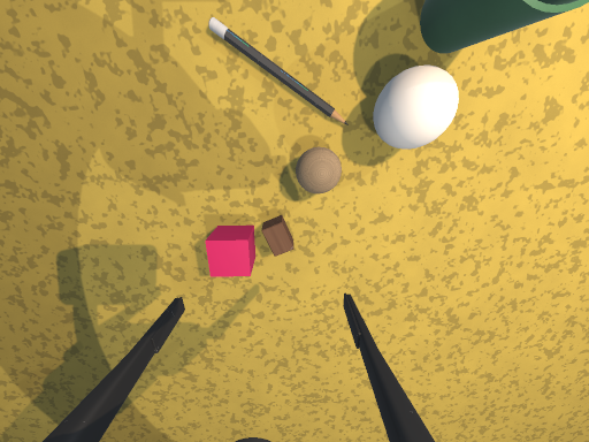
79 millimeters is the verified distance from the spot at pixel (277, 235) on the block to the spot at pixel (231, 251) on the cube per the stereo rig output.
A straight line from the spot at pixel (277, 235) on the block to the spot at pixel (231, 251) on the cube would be 79 millimeters long.
